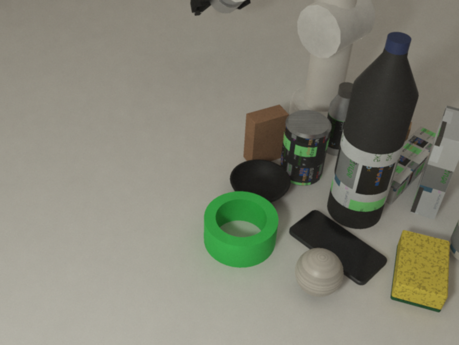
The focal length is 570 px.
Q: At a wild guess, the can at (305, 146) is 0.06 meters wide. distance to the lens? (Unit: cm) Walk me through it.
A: Actual size ≈ 7.1 cm
Opposite edges: (282, 144), (326, 151)
Size in the image = sqrt((326 - 282)^2 + (151 - 144)^2) = 45 px
Depth = focal length * actual size / size in the image = 570 * 7.1 / 45 = 89.9 cm
